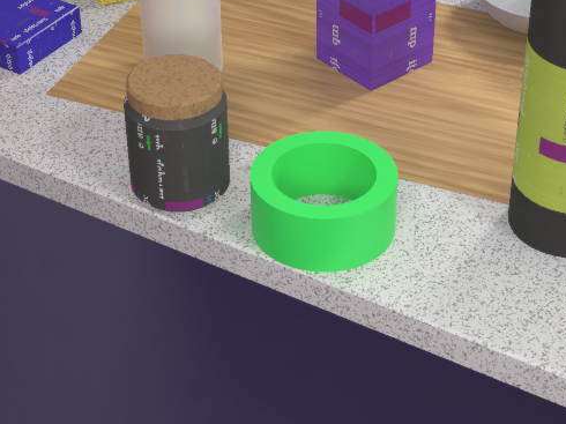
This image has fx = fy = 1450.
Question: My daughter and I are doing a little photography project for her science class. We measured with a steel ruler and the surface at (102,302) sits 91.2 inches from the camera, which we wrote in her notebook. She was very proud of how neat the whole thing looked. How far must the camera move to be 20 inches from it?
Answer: It works out to 71.2 inches.

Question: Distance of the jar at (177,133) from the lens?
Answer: In camera coordinates, the jar at (177,133) has a depth of 43.6 inches.

